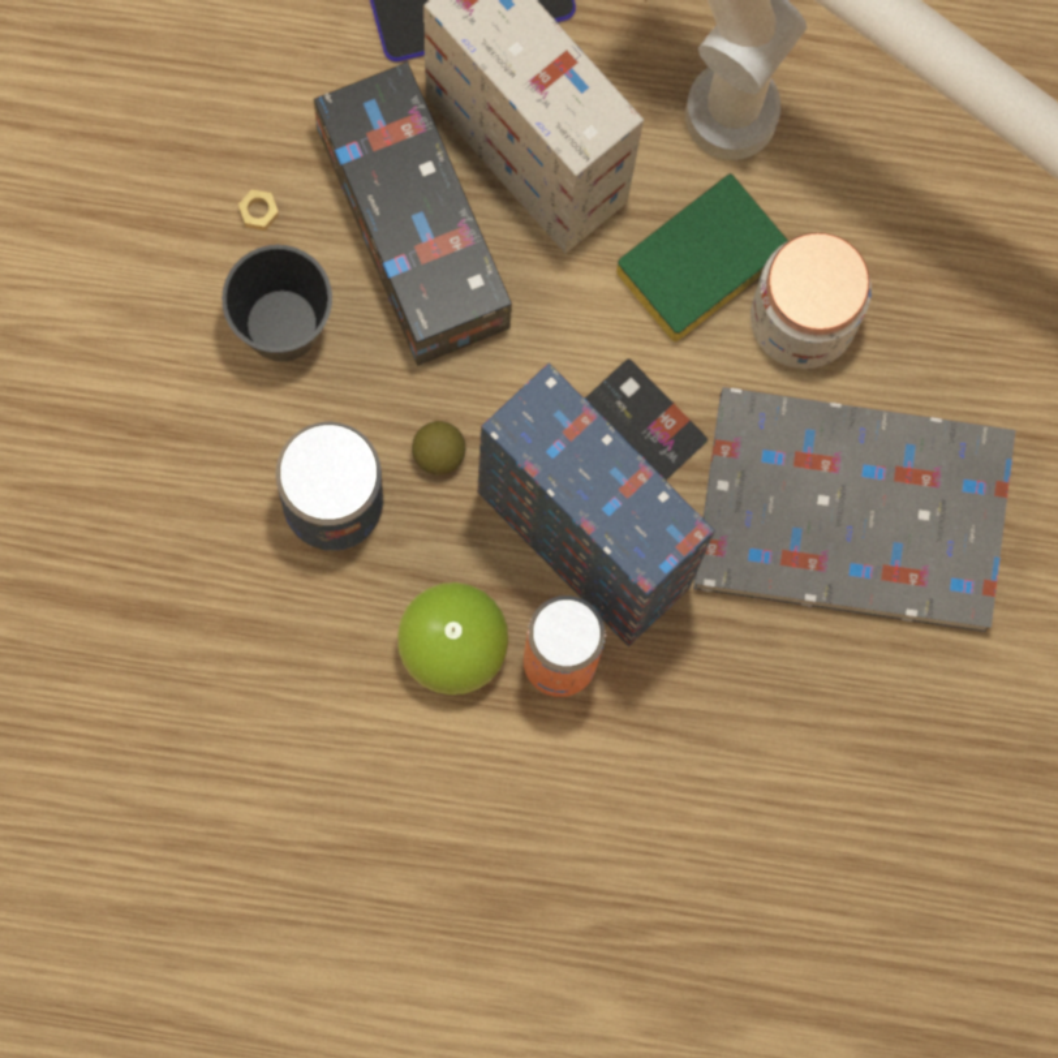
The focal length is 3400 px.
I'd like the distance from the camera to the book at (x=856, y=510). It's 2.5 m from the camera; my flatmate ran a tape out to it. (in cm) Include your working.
Distance from the camera ≈ 250.0 cm (given)
So the depth is 250.0 cm.
